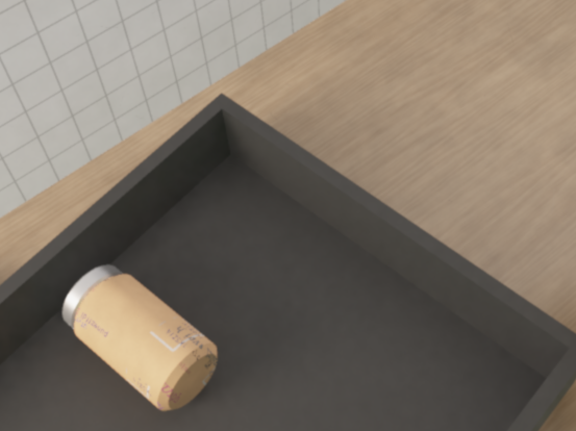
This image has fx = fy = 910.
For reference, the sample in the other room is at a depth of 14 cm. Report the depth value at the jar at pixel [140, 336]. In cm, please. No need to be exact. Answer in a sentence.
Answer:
I'd estimate 73 cm.
